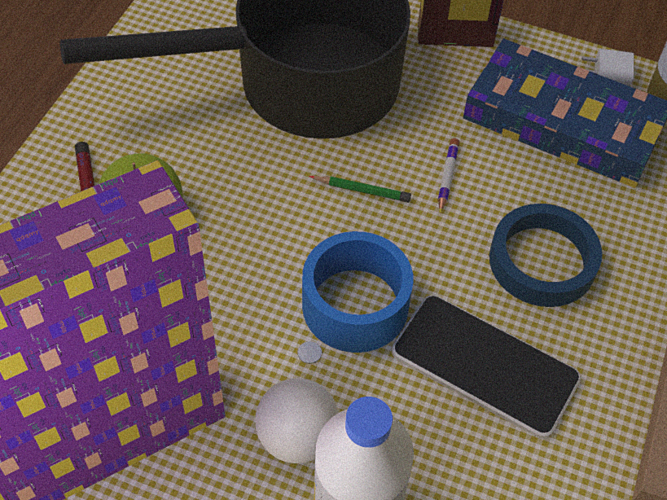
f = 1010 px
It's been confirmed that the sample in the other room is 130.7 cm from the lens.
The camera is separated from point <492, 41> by 108.4 cm.
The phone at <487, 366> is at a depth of 86 cm.
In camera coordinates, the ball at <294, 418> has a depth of 76.6 cm.
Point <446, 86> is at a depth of 105.6 cm.
